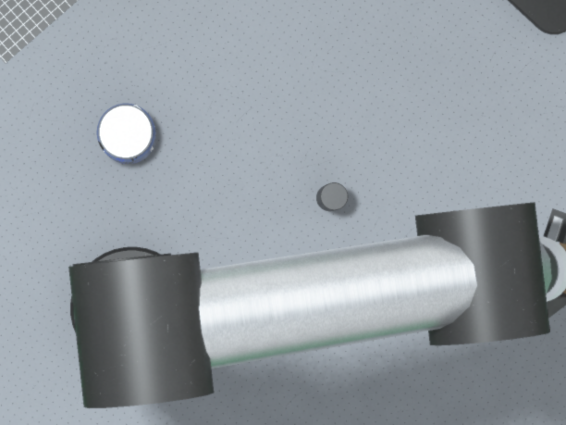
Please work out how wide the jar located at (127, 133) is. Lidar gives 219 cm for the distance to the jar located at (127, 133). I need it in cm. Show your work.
Distance from the camera = 219.0 cm (from the question)
Edges: (97, 133), (155, 133)
Size in the image = 155 - 97 = 58 px
Focal length ≈ 2410 px
Physical size = distance from the camera × size in the image / focal length = 219.0 × 58 / 2410 = 5.3 cm
